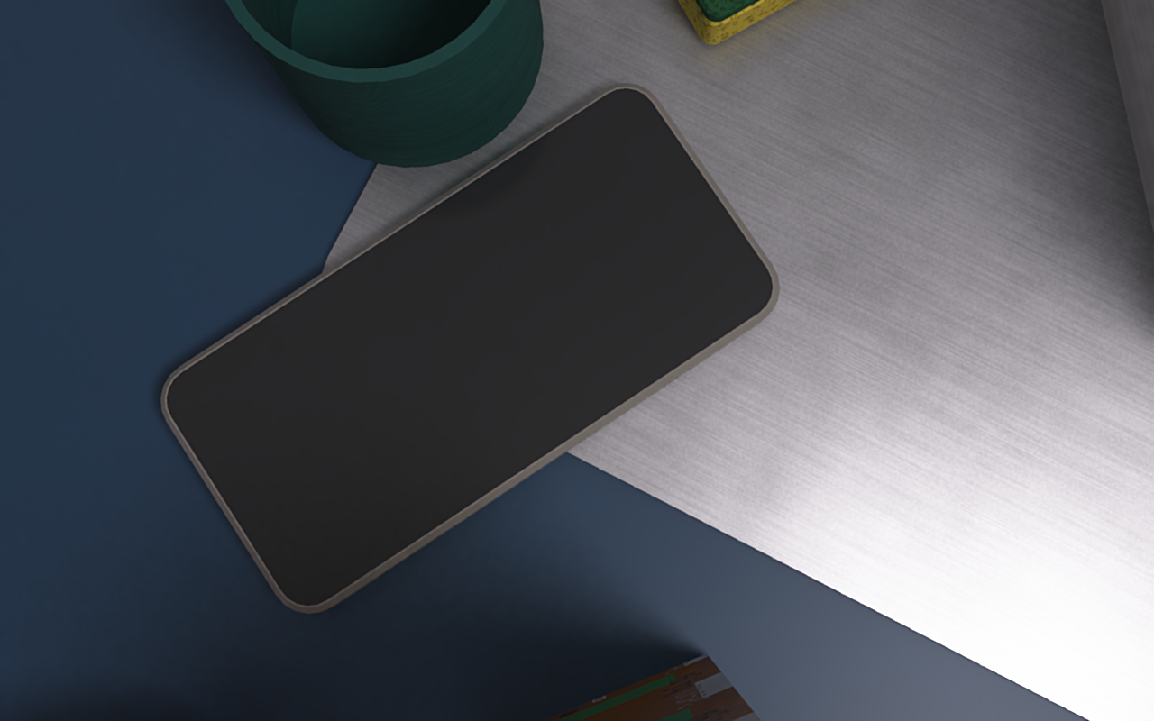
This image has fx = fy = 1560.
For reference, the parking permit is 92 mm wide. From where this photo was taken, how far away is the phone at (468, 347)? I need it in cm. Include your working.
Actual span: about 7.4 cm
Endpoints: (391, 228), (546, 464)
Apparent span = sqrt((546 - 391)^2 + (464 - 228)^2) = 282 px
Distance from the camera = focal length * actual span / apparent span = 1560 * 7.4 / 282 = 40.9 cm
